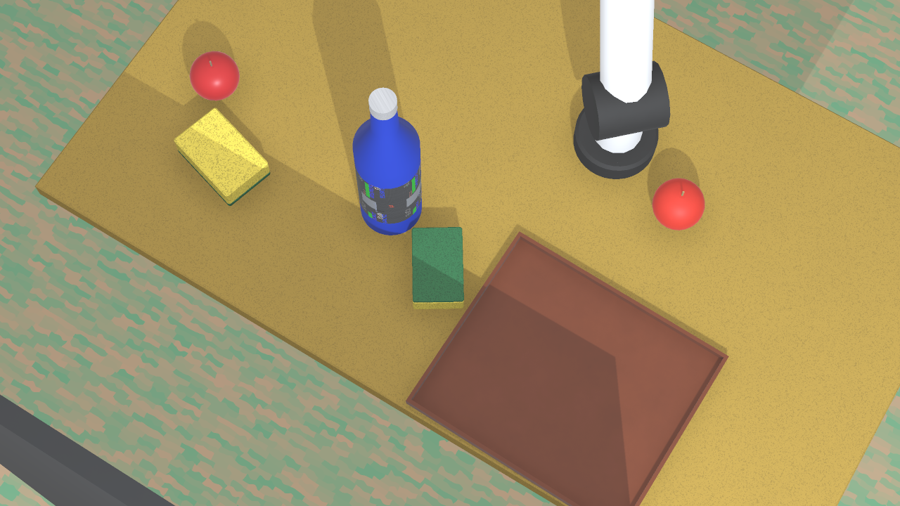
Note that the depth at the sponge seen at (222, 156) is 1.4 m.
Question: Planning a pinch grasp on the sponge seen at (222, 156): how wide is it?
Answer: 0.05 m

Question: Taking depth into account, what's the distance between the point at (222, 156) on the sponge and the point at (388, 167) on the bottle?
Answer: 0.21 m

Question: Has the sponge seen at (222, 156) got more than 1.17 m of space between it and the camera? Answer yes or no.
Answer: yes

